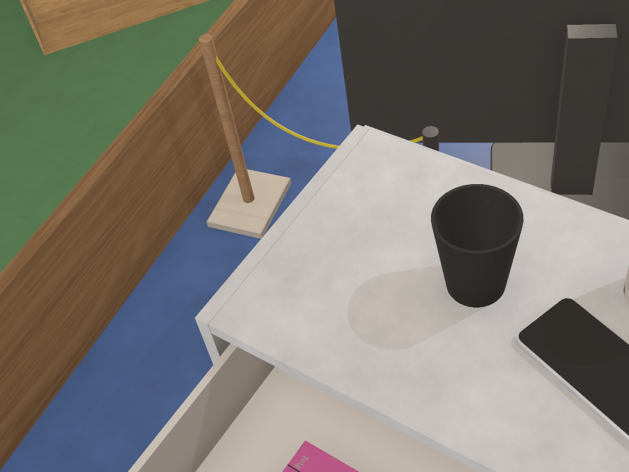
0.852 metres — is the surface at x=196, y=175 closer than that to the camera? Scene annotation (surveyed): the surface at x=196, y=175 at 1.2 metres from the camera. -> No
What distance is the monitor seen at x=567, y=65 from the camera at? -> 0.985 metres
